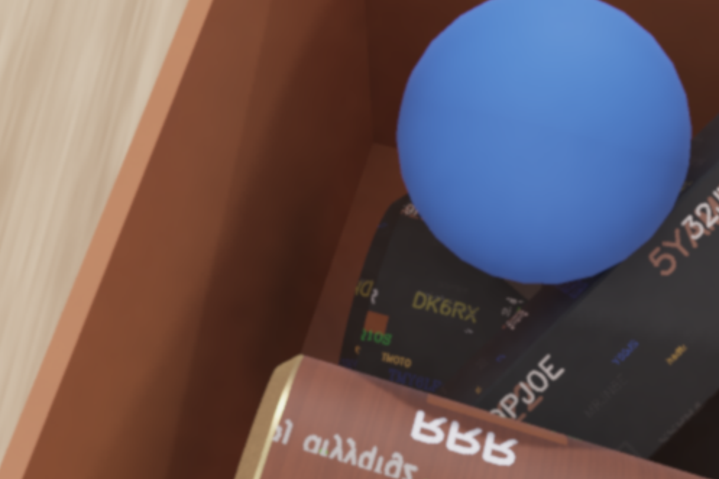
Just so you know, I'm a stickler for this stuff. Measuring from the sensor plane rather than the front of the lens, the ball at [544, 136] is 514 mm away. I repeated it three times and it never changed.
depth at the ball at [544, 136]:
514 mm
